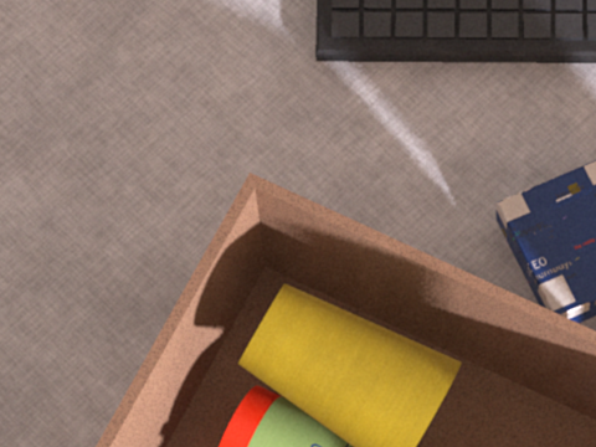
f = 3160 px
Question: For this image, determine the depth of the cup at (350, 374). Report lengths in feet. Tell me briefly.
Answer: It's roughly 5.5 feet from the lens.

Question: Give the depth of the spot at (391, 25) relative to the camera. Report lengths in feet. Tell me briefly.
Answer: It's about 6.2 feet away.

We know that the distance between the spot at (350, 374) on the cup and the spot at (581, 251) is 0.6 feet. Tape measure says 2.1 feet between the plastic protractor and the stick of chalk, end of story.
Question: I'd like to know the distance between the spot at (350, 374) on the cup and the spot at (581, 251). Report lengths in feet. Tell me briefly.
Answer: Based on your figure, 0.6 feet.

